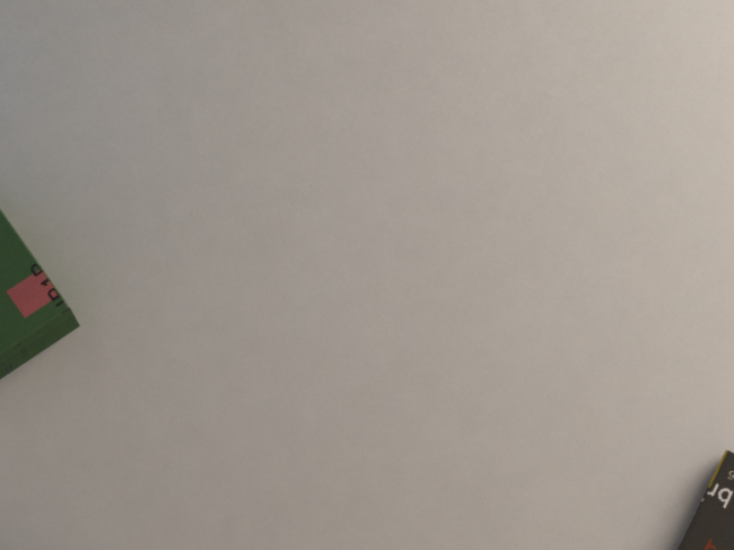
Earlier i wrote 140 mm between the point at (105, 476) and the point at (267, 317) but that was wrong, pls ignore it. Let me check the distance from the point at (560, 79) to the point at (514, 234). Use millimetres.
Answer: Straight line: 88 mm.
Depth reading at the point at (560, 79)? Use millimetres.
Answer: Somewhere near 997 mm.
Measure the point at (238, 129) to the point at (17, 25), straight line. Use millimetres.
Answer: Around 130 mm, point to point.
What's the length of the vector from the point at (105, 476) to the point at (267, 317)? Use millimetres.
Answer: Roughly 107 mm in a straight line.
